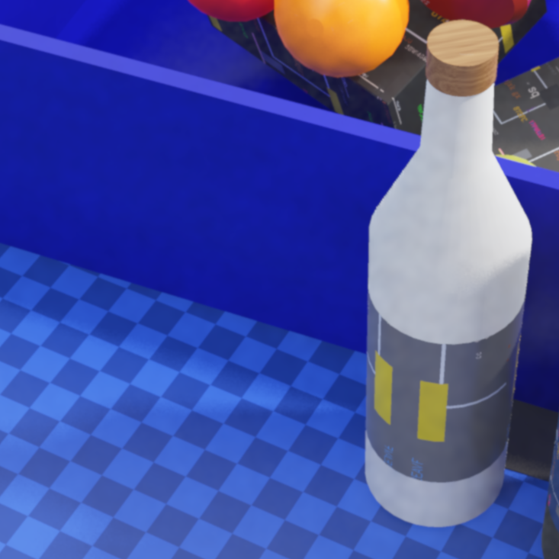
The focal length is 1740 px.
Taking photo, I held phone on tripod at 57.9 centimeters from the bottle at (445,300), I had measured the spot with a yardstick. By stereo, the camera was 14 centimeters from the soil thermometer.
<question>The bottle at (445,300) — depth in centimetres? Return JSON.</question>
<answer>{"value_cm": 57.9}</answer>
